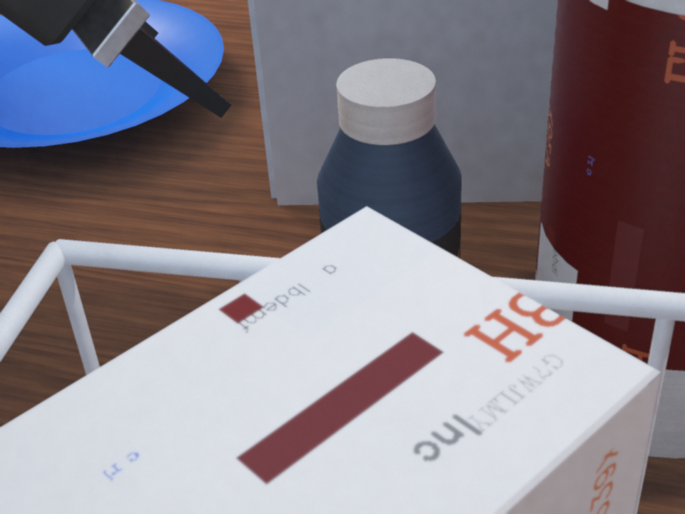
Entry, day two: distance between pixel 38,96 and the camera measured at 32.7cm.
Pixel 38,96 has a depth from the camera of 32.7cm.
